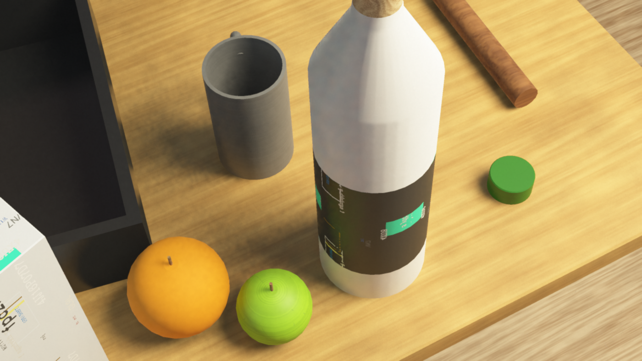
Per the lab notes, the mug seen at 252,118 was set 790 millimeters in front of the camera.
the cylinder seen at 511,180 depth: 828 millimeters.
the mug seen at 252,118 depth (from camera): 790 millimeters.
